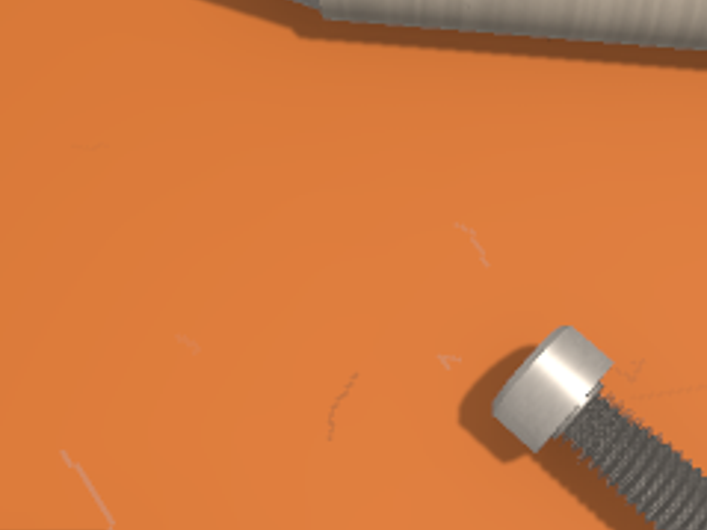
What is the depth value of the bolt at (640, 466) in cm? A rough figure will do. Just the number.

11

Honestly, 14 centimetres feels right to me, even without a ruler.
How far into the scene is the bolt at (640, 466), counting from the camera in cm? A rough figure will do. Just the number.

11

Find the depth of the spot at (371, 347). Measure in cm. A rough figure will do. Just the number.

13

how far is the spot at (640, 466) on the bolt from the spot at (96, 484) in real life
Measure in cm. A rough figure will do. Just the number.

7

